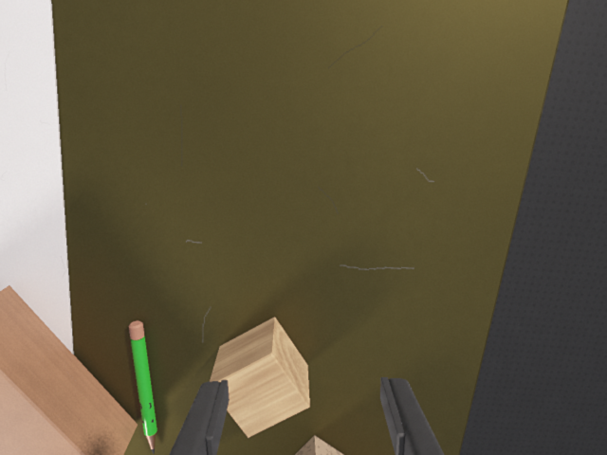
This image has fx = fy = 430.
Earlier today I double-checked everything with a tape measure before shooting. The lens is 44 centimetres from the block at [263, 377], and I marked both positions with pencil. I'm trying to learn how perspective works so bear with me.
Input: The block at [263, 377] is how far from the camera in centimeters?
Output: 44 centimetres.
